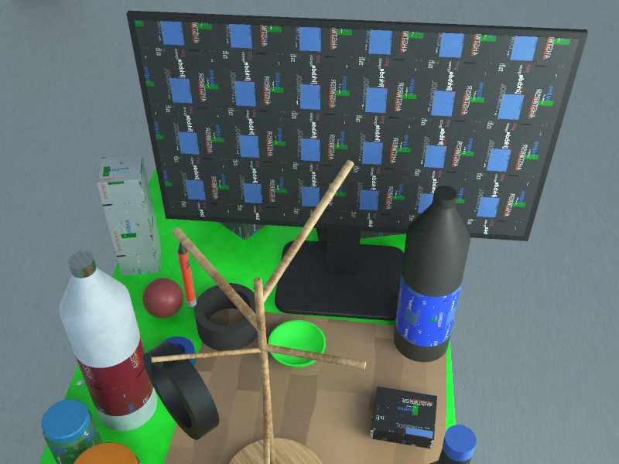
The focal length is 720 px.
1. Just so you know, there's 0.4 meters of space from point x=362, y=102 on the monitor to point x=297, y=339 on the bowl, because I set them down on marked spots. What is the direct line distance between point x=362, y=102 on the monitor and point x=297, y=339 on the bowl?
0.4 meters
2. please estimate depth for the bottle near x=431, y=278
0.997 meters
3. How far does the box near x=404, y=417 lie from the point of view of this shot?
1.024 meters
